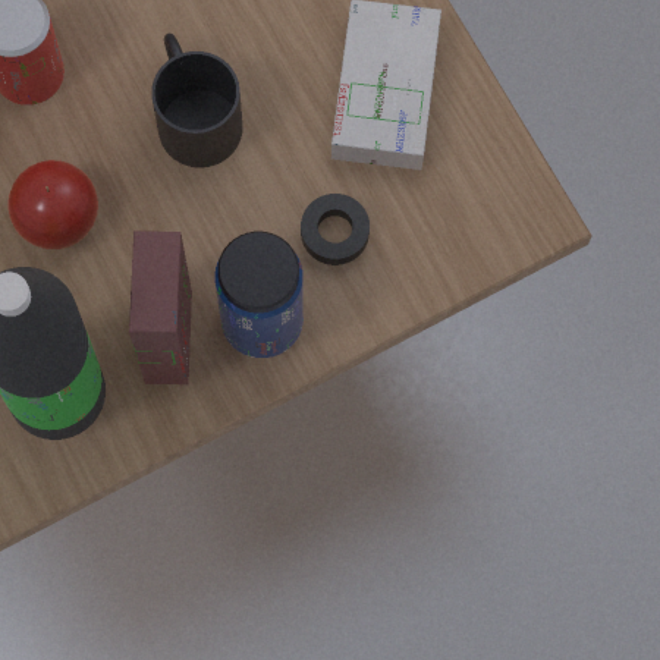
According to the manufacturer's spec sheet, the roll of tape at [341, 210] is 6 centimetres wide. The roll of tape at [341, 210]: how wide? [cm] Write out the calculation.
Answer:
True size ≈ 6.0 cm (as stated)
So the width is 6.0 cm.
